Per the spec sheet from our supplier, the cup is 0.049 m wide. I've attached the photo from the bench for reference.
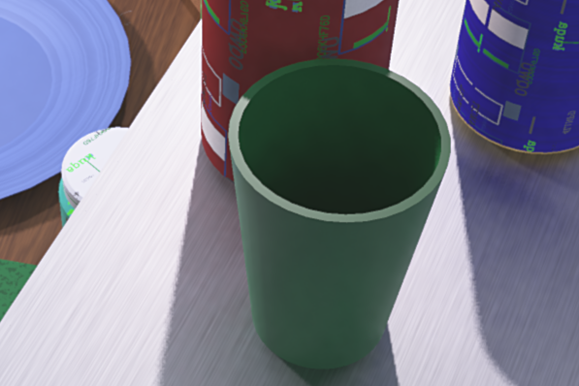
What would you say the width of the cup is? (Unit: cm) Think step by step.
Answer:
True size = 4.9 cm, as given
Answer: 4.9 cm
